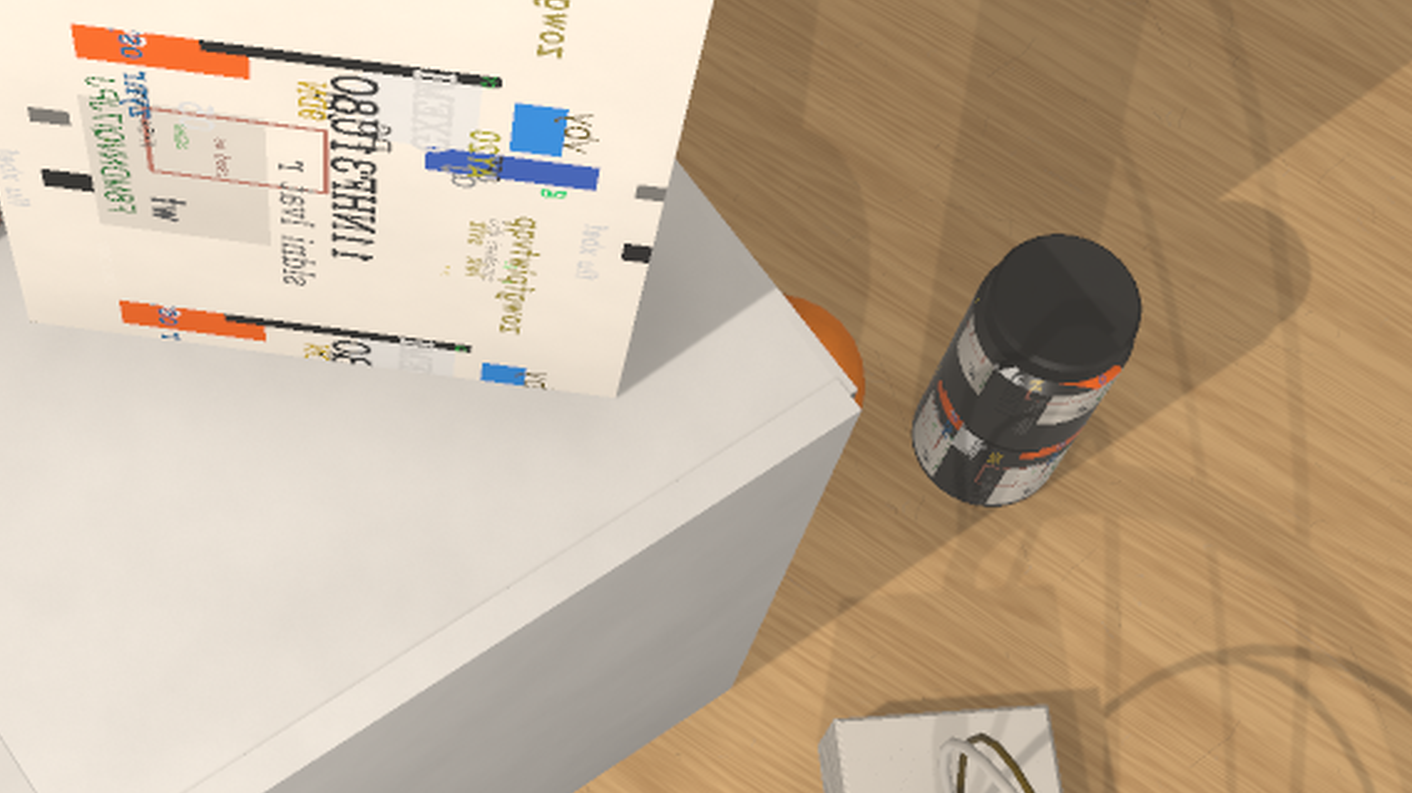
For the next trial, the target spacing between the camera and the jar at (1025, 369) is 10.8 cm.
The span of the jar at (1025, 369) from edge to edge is 6.1 cm.
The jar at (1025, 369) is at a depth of 105.5 cm.
